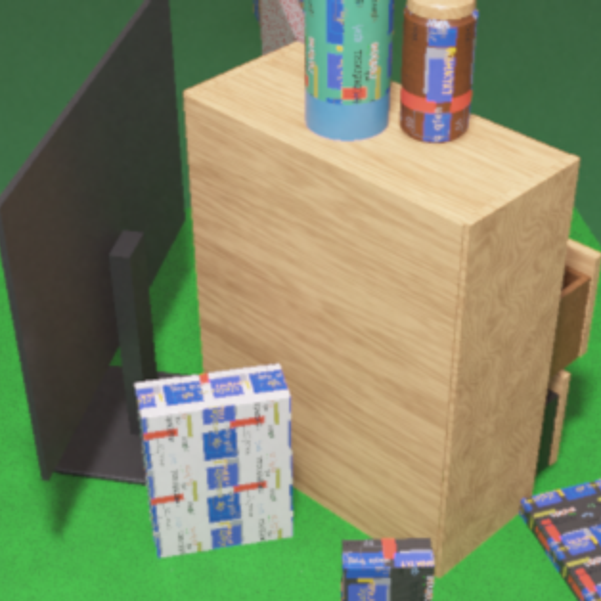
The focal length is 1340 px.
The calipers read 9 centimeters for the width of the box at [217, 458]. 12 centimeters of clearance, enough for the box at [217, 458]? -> Yes.
